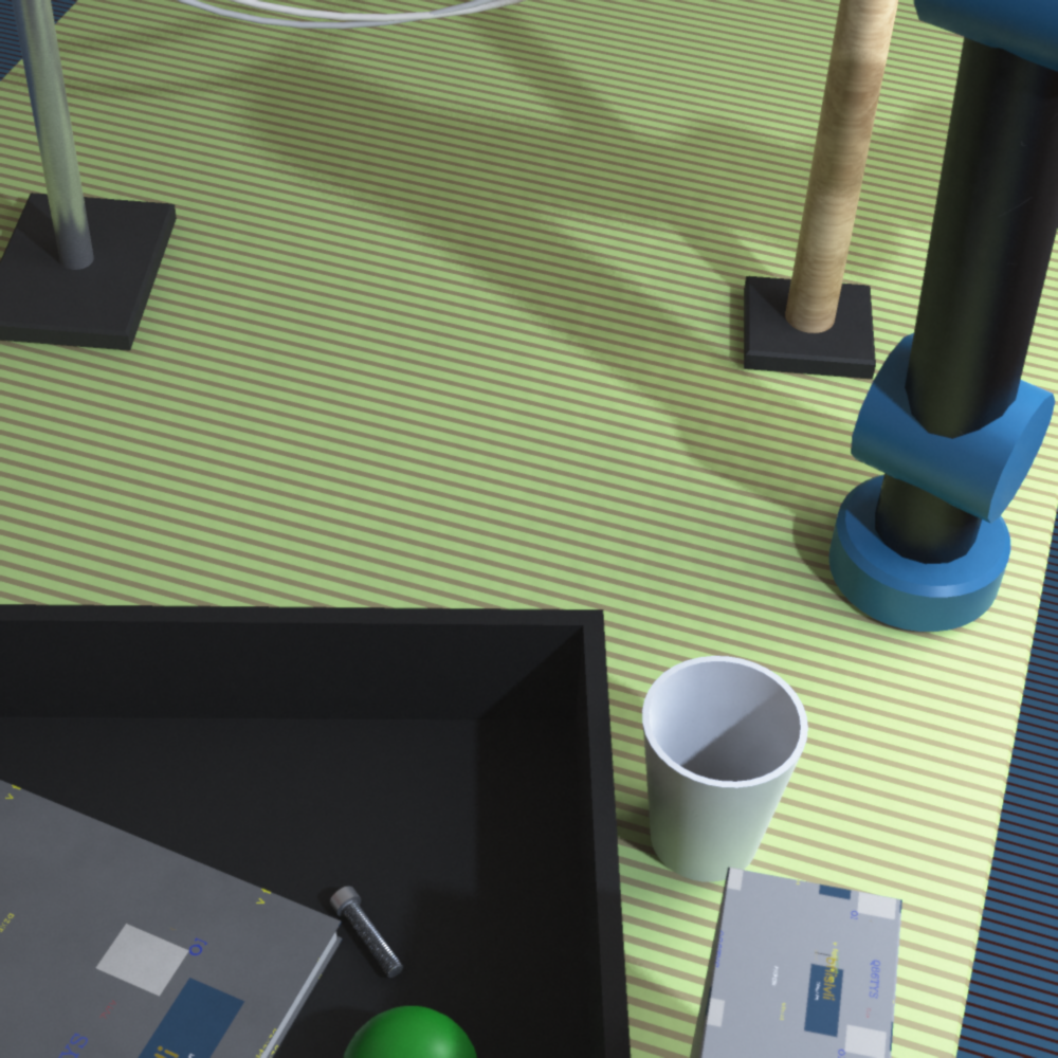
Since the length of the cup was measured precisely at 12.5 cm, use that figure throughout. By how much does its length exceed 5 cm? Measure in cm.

7.5 cm.

